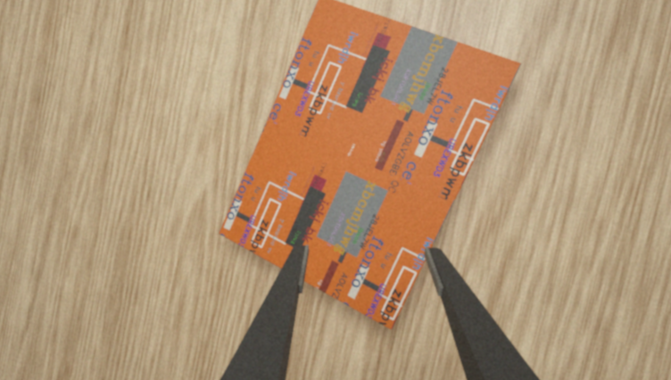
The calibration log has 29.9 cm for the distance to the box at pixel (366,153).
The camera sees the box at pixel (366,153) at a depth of 29.9 cm.
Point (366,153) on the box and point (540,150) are 14 cm apart.
